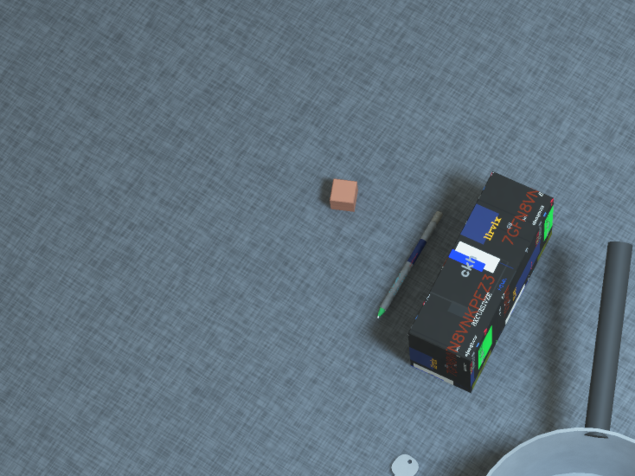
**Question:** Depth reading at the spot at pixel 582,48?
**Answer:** 2.57m.

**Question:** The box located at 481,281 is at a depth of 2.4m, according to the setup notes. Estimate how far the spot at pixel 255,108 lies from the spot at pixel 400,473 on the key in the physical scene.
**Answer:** 0.39m.

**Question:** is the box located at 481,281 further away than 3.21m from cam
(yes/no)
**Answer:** No.

